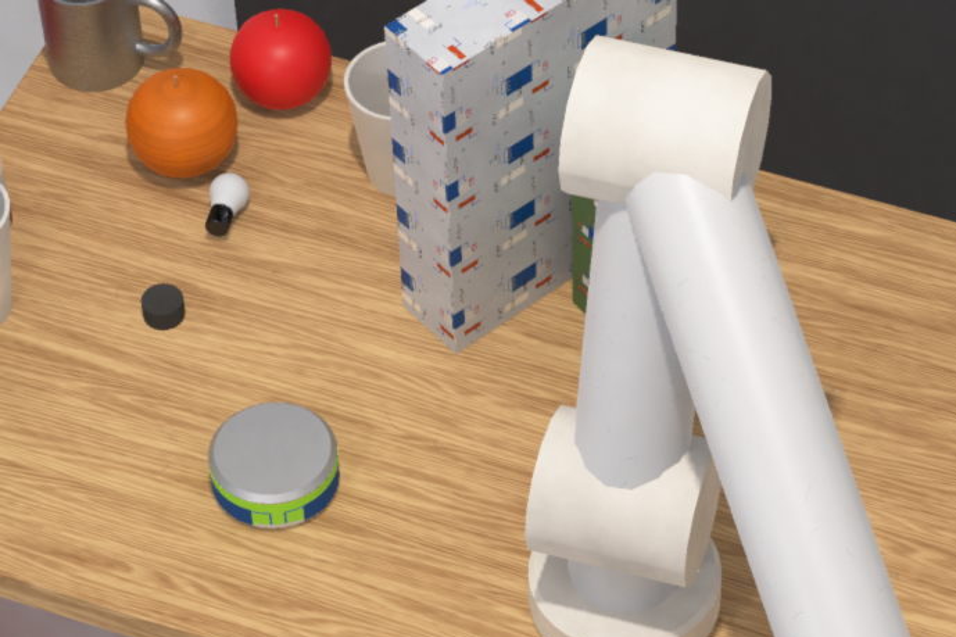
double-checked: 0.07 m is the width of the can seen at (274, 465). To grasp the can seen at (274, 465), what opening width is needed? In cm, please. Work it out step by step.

True size: about 7.0 cm (given)
So the width is 7.0 cm.
